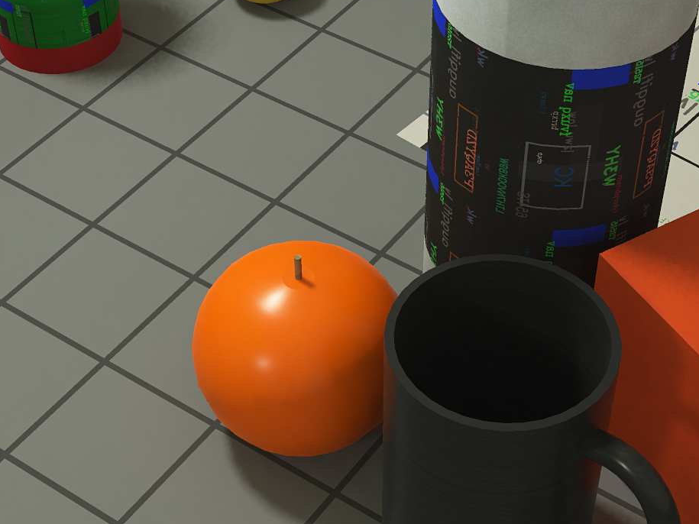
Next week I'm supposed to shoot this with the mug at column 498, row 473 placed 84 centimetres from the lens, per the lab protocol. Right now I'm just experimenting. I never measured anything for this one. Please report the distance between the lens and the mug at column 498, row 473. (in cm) 46.1 centimeters.
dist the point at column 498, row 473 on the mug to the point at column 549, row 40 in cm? 13.4 centimeters.
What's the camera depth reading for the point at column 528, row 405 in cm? 54.1 centimeters.
